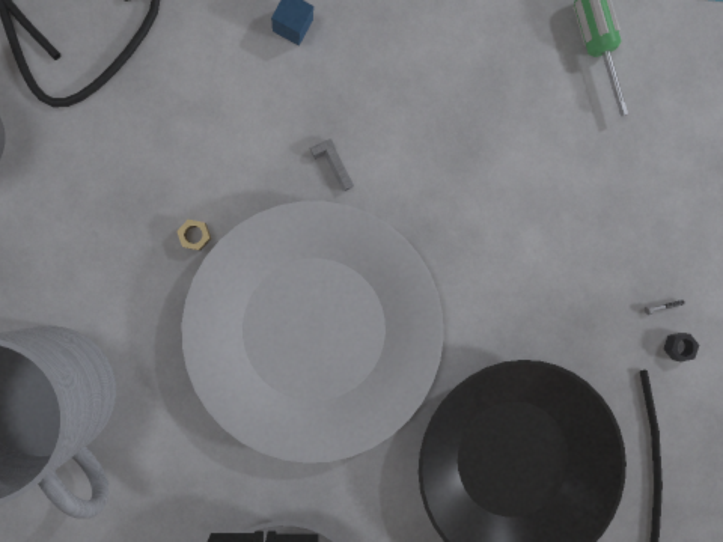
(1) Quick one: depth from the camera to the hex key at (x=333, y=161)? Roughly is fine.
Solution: Along the camera's viewing axis, the hex key at (x=333, y=161) is 40 cm out.
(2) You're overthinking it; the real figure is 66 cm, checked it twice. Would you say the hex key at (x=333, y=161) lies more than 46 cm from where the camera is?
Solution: Yes
